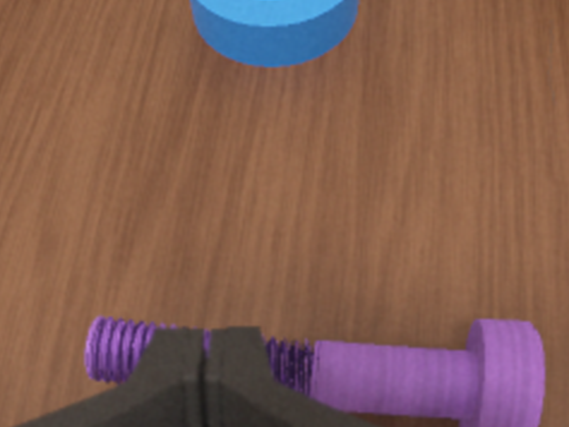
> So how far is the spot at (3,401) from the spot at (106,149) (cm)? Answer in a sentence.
In the real scene, the spot at (3,401) and the spot at (106,149) are separated by 7.8 centimeters, point to point.
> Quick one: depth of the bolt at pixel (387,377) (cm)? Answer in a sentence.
Relative to the camera, the bolt at pixel (387,377) sits at a depth of 16.4 centimeters.
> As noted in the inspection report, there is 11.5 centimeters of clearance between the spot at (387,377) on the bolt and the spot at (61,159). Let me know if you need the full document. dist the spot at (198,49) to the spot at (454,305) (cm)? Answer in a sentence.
The 3D distance between the spot at (198,49) and the spot at (454,305) comes to 11.1 centimeters.
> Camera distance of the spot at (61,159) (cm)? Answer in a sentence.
The spot at (61,159) has a depth from the camera of 22 centimeters.
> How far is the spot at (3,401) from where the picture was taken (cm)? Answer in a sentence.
The spot at (3,401) sits 18.7 centimeters from the camera.
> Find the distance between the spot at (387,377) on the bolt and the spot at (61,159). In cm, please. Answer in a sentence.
The vector from the spot at (387,377) on the bolt to the spot at (61,159) has a length of 11.5 centimeters.
